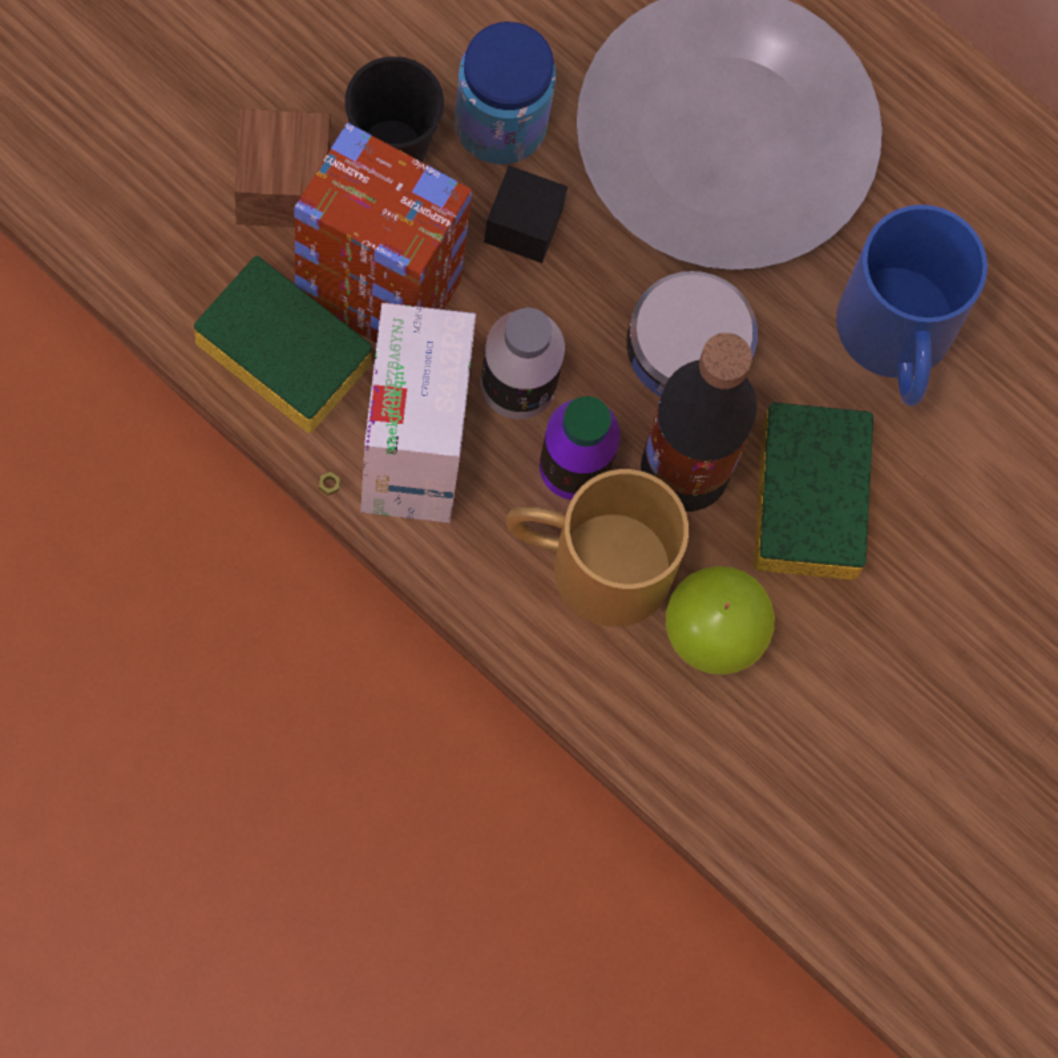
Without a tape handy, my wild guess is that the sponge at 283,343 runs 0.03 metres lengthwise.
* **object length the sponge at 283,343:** 0.11 metres
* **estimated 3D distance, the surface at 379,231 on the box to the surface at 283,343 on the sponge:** 0.15 metres
